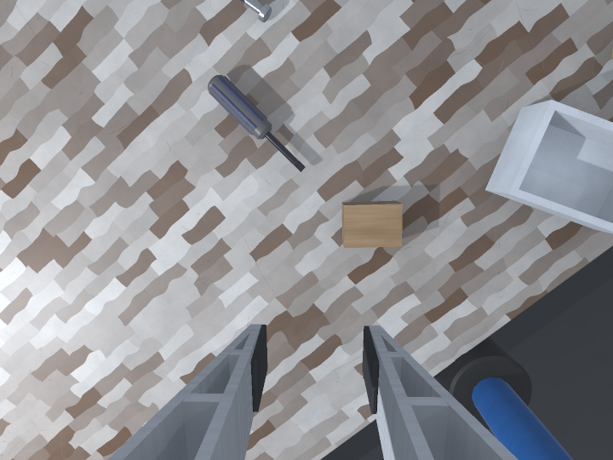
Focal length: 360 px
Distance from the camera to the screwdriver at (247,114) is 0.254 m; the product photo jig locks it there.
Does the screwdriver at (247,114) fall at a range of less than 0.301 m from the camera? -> Yes.
